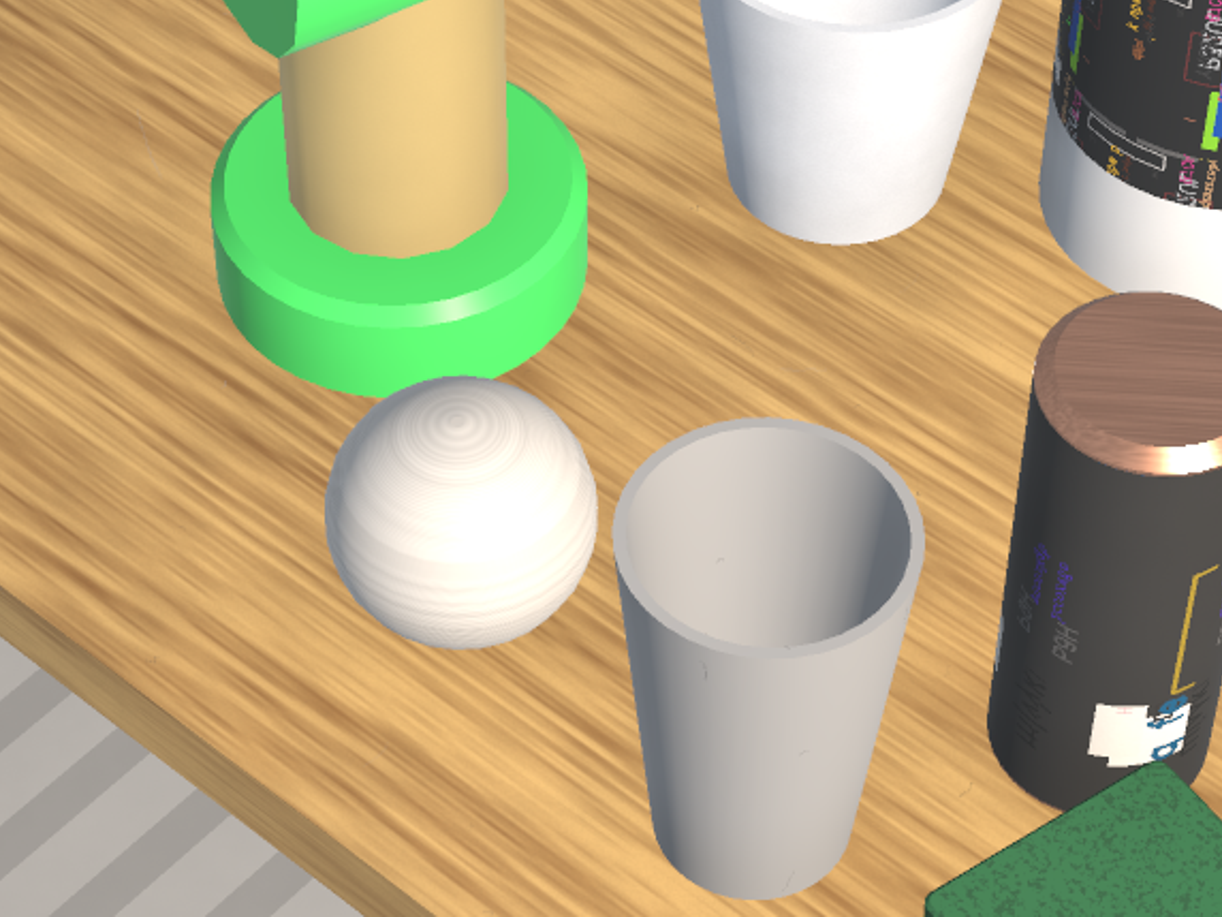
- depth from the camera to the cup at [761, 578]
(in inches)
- About 34.7 inches.
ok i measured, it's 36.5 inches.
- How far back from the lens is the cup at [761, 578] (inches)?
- 36.5 inches.
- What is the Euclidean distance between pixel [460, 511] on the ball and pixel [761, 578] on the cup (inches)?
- About 3 inches.
